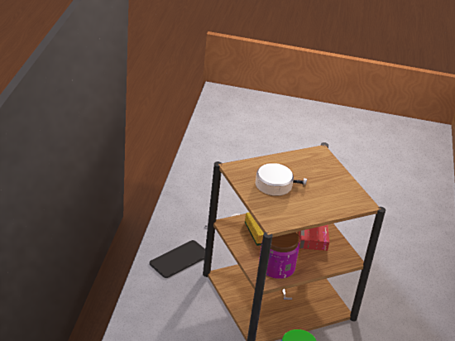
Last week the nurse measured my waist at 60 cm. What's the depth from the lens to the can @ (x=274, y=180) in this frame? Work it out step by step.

True size: about 8.4 cm
Edges: (256, 180), (293, 180)
Apparent size = 293 - 256 = 37 px
Focal length: about 860 px
Depth = focal length * true size / apparent size = 860 * 8.4 / 37 = 195.2 cm
